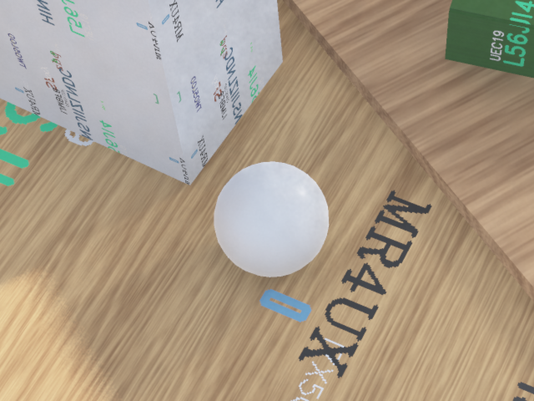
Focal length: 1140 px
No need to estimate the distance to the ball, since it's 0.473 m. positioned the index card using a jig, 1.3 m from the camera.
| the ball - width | 0.049 m |
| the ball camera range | 0.473 m |
